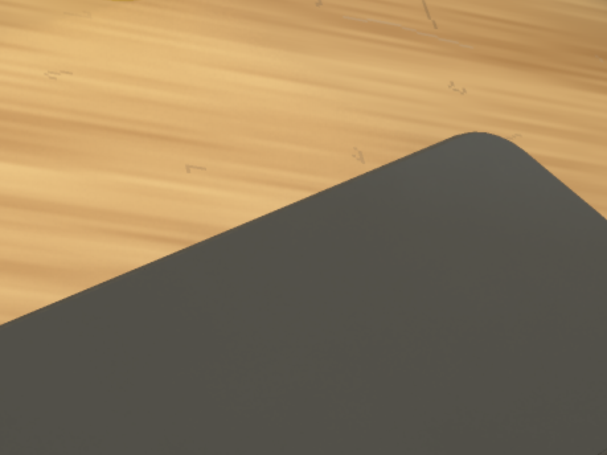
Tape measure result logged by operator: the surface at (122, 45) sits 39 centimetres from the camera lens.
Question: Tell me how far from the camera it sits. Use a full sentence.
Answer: The camera is separated from the surface at (122, 45) by 39 centimetres.

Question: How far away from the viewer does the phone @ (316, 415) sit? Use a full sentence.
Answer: The camera sees the phone @ (316, 415) at a depth of 31.9 centimetres.

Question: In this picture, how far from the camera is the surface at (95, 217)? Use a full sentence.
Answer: The distance from the camera to the surface at (95, 217) is 35.1 centimetres.

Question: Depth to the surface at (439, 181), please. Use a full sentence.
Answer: The surface at (439, 181) has a depth from the camera of 37.6 centimetres.

